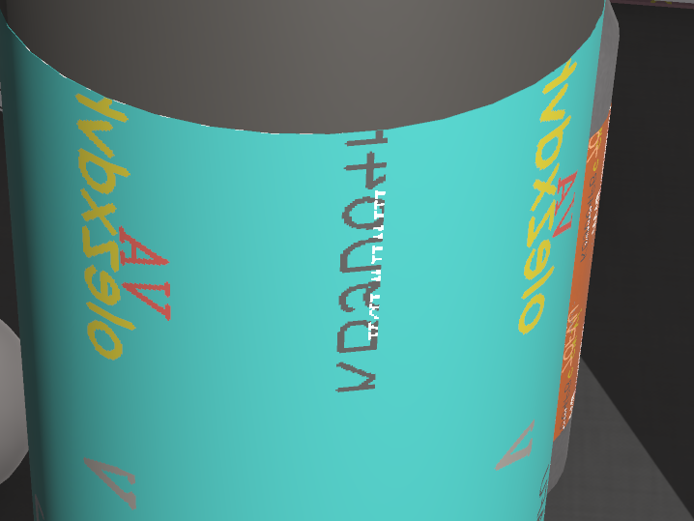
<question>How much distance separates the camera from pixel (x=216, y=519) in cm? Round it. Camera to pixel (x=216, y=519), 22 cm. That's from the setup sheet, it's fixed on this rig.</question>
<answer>22 cm.</answer>
